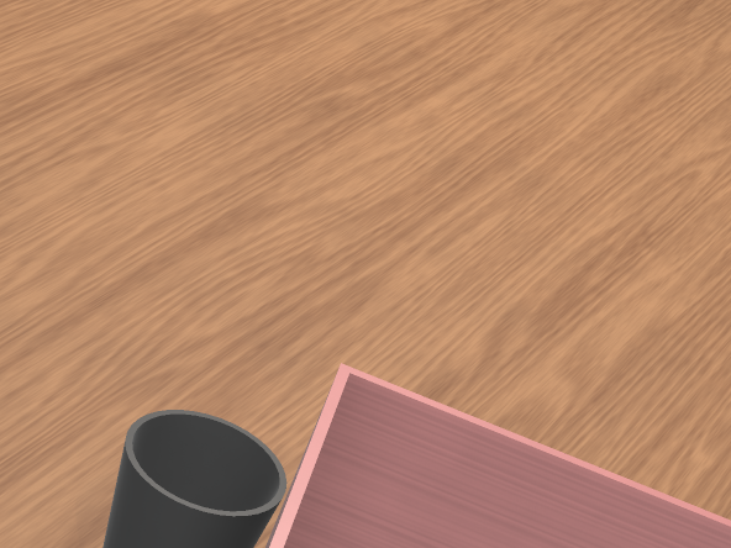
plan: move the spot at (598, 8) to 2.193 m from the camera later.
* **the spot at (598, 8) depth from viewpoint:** 1.795 m
